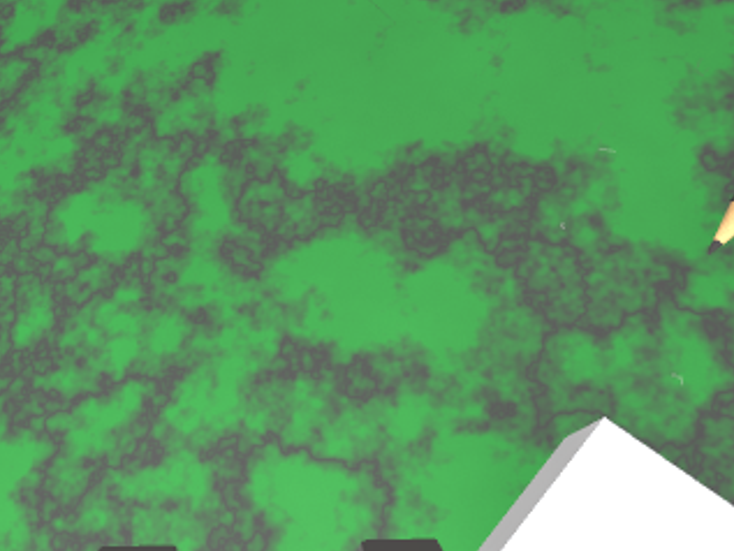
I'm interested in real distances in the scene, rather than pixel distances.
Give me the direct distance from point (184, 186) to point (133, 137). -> 28 mm
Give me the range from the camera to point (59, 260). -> 215 mm
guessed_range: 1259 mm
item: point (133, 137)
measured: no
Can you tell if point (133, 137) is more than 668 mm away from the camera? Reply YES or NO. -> NO
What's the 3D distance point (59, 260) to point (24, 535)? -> 90 mm
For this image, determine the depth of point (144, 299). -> 208 mm
